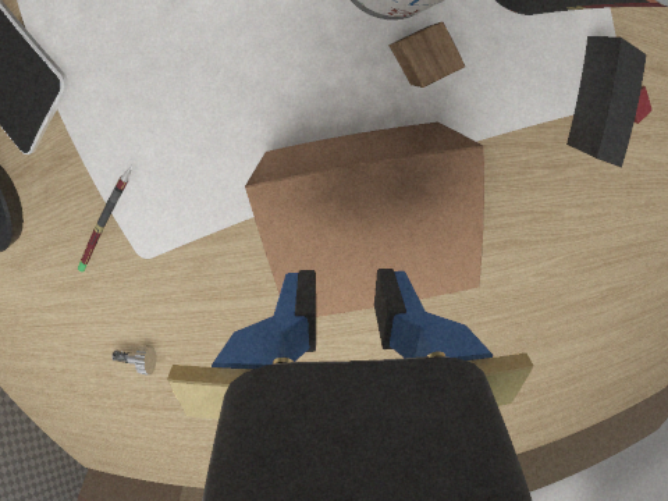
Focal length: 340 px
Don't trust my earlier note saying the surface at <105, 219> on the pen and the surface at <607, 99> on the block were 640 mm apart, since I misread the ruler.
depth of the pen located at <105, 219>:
215 mm
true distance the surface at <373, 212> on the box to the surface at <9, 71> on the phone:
287 mm
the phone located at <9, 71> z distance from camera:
144 mm
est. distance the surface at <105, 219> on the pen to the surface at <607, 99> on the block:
367 mm
